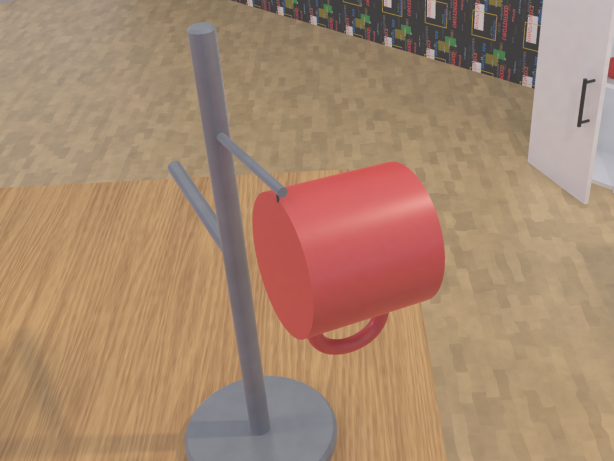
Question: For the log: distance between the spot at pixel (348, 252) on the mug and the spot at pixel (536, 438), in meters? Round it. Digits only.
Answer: 1.29

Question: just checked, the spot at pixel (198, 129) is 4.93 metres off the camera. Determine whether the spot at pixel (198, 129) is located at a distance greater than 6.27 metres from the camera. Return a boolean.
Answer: false

